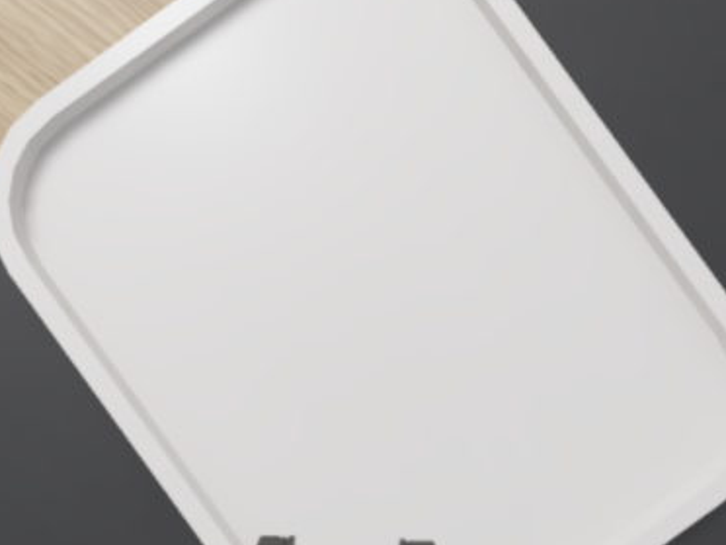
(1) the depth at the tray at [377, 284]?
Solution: about 18.7 centimetres
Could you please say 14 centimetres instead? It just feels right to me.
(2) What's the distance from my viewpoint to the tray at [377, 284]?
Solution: about 18.7 centimetres
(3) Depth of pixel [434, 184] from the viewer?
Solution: about 19 centimetres
